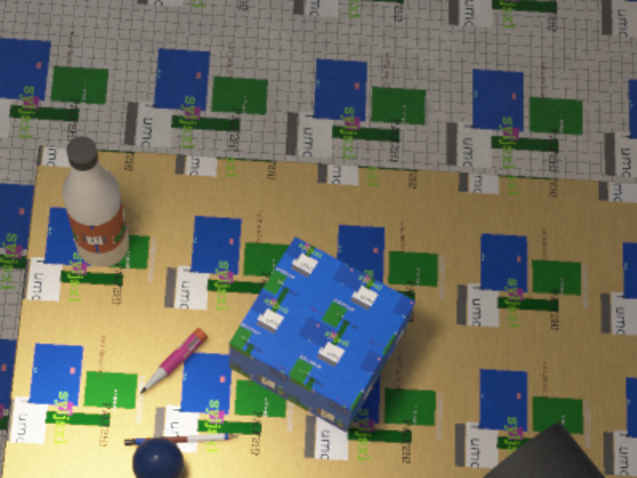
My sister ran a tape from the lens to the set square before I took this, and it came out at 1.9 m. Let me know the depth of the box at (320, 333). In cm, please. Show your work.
Physical size ~ 15.5 cm
Opposite edges: (257, 298), (382, 368)
Size in the image = sqrt((382 - 257)**2 + (368 - 298)**2) = 143 px
Focal length ~ 1430 px
Distance = focal length * physical size / size in the image = 1430 * 15.5 / 143 = 155.0 cm
